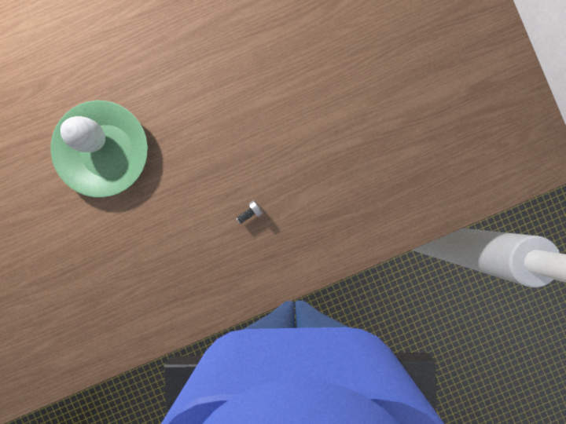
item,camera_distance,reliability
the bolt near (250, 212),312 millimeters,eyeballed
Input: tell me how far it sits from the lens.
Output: 402 millimeters
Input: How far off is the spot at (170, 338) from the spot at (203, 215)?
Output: 232 millimeters
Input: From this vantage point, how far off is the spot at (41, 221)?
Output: 425 millimeters
